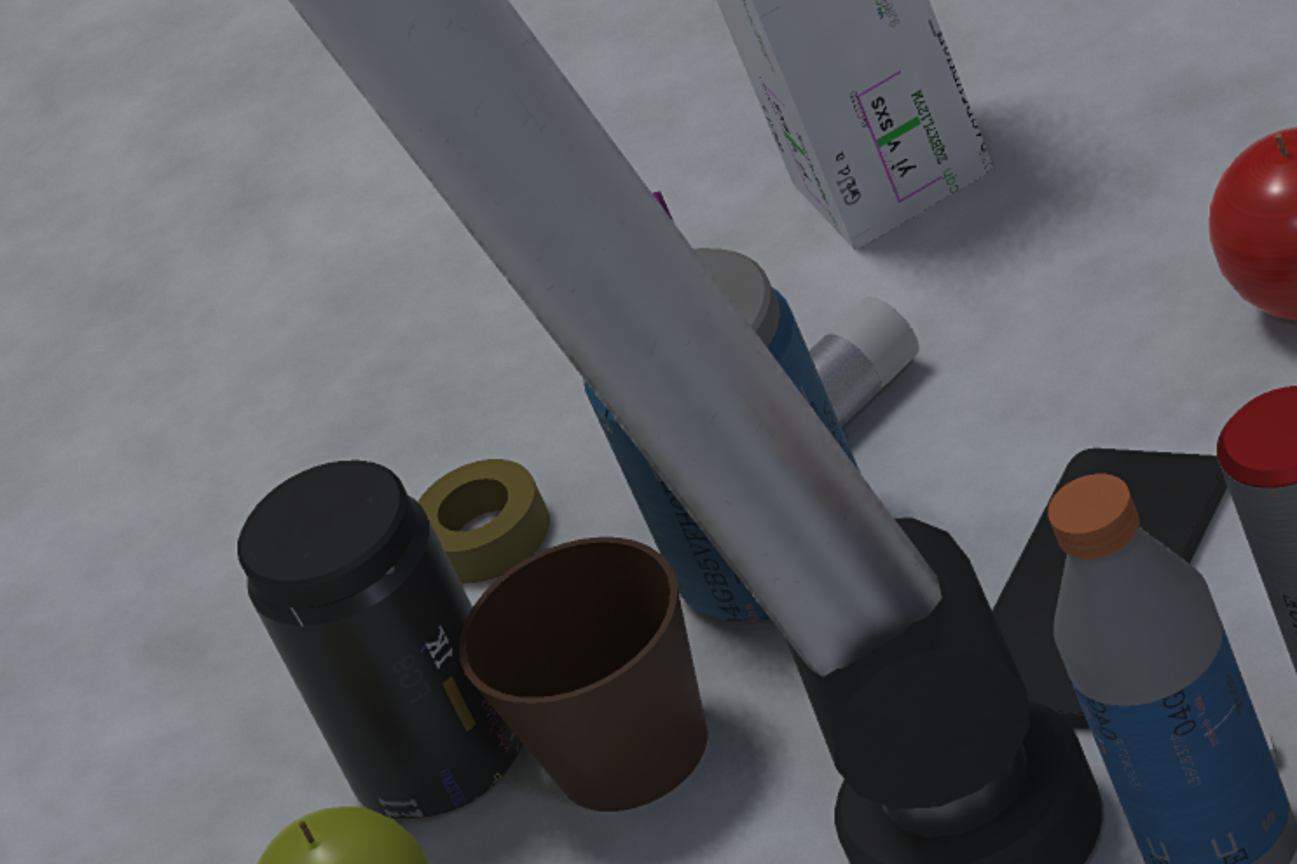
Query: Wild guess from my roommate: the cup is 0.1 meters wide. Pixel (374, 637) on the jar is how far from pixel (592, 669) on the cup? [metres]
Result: 0.11
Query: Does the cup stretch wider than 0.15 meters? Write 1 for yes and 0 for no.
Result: 0
